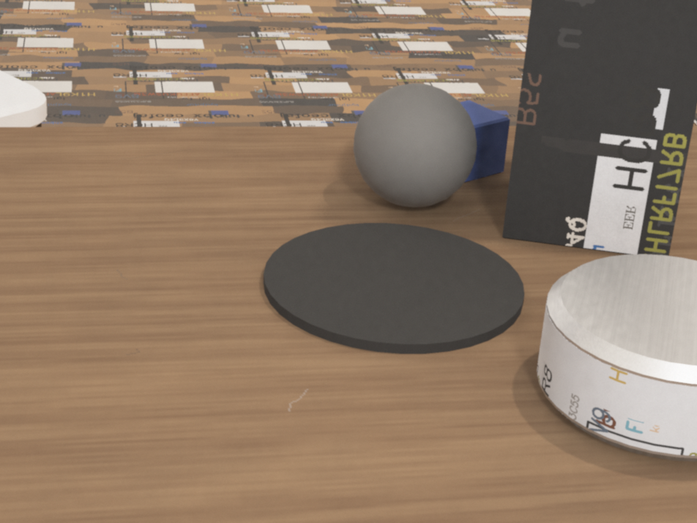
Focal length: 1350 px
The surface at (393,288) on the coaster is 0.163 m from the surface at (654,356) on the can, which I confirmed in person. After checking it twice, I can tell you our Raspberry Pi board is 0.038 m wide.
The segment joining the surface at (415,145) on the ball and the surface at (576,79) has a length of 0.093 m.
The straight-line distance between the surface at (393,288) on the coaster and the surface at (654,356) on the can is 0.163 m.
